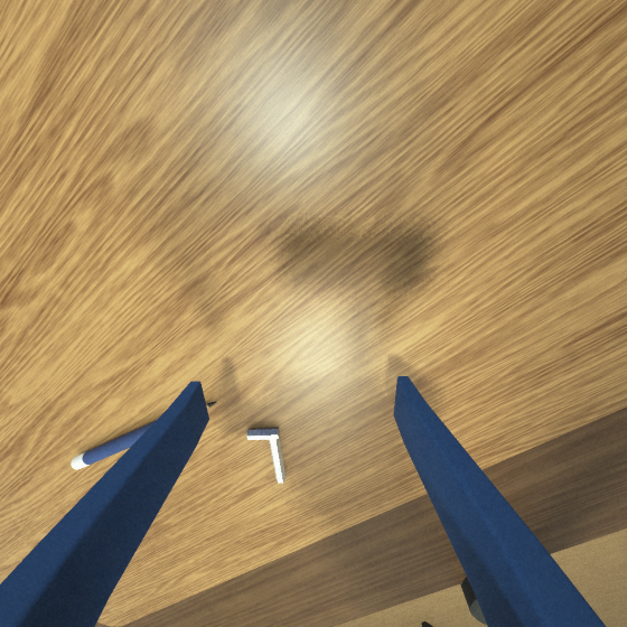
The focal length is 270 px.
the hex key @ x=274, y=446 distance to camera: 18.9 cm
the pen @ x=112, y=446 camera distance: 18.9 cm
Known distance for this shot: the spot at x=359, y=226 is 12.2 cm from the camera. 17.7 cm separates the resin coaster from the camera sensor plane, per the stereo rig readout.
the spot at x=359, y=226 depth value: 12.2 cm
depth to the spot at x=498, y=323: 14.2 cm
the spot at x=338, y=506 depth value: 21.1 cm
